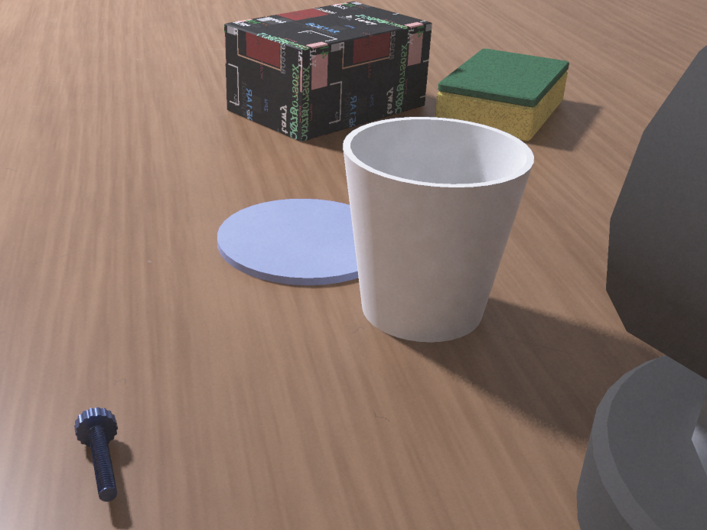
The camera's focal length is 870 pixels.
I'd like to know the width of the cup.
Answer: around 6.6 cm
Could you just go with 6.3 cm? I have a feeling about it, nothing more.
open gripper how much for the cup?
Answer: around 6.6 cm
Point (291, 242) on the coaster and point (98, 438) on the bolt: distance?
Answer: around 17.4 cm
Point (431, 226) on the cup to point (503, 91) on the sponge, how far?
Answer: around 28.1 cm
